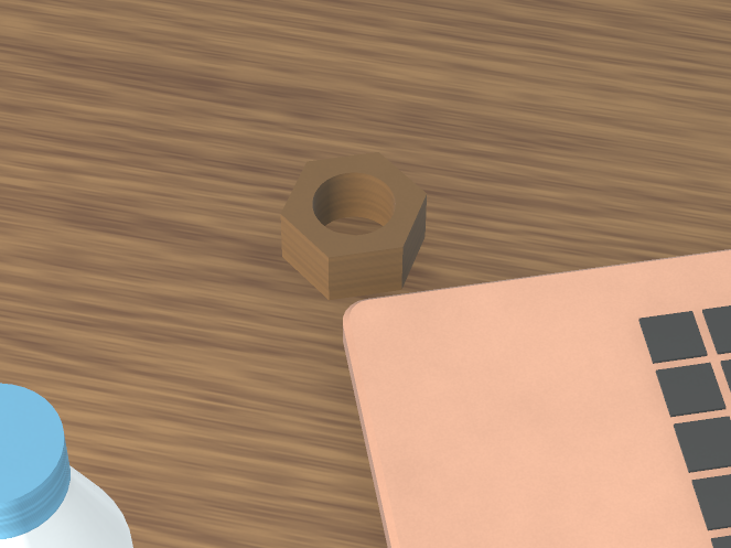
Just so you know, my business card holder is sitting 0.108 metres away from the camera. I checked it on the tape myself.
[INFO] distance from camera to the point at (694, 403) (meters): 0.613
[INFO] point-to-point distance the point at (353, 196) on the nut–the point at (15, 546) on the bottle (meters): 0.245
